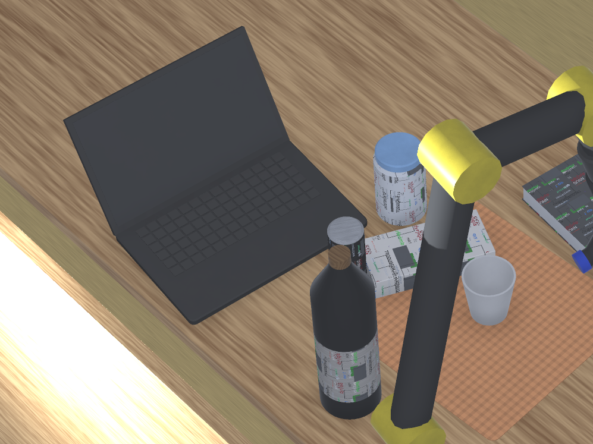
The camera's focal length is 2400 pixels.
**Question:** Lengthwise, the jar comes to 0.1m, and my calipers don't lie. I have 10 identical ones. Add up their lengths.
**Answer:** 1m

